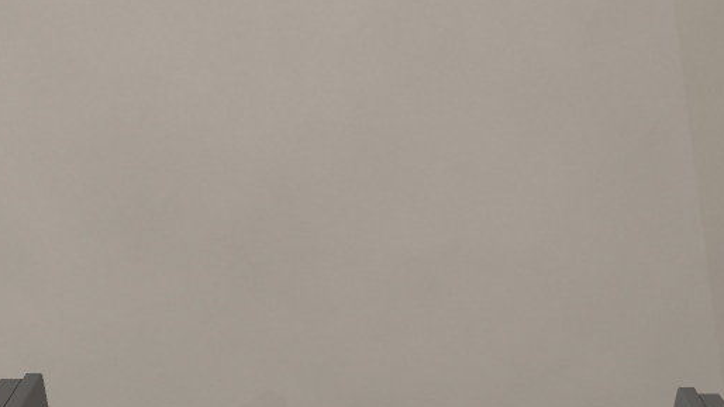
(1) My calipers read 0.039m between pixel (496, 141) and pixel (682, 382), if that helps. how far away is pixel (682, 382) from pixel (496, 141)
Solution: 0.039m
